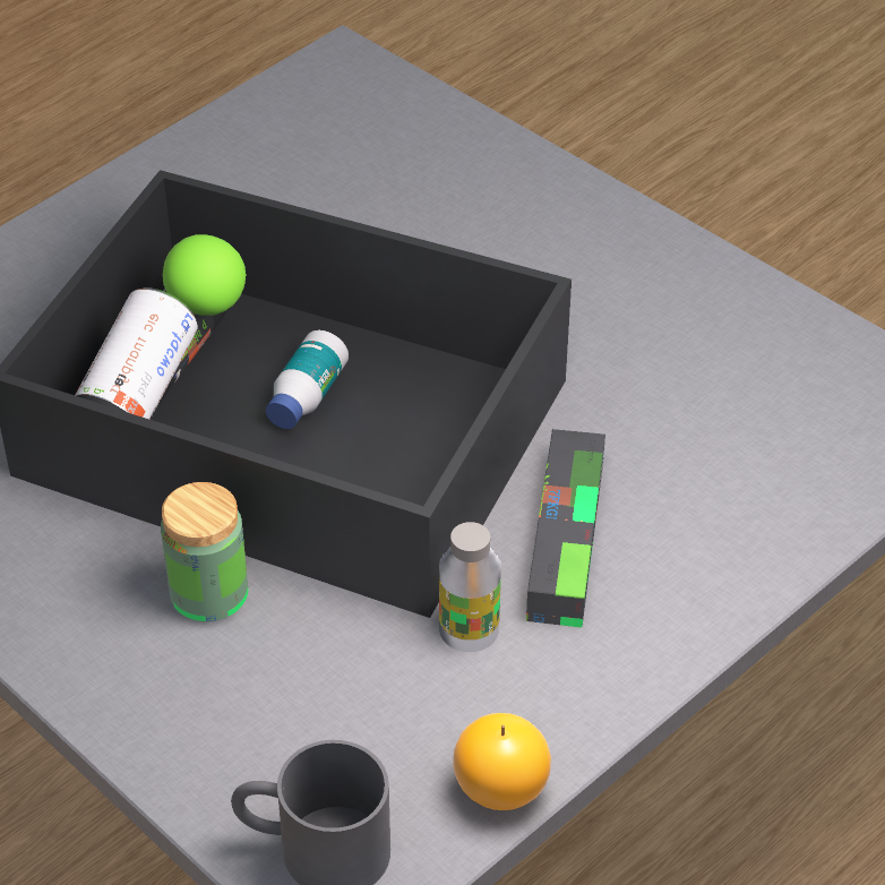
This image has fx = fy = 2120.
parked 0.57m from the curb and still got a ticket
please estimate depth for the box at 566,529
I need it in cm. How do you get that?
Physical size ≈ 4.4 cm
Opposite edges: (538, 524), (593, 531)
Size in pixels = √((593 - 538)² + (531 - 524)²) = 55 px
Distance from the camera = focal length × physical size / size in pixels = 2120 × 4.4 / 55 = 169.6 cm
